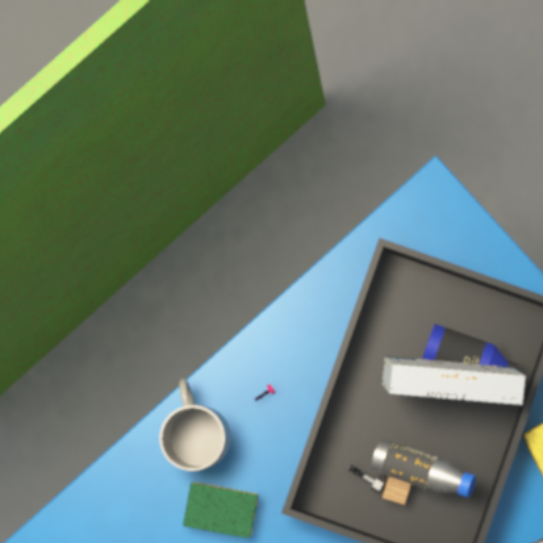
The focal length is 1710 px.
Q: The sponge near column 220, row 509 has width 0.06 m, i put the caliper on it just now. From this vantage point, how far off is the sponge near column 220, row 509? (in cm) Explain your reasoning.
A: Actual size ≈ 6.0 cm (as stated)
Opposite edges: (216, 531), (224, 488)
Size in pixels = sqrt((224 - 216)^2 + (531 - 488)^2) = 44 px
Distance from the camera = focal length * actual size / size in pixels = 1710 * 6.0 / 44 = 233.2 cm
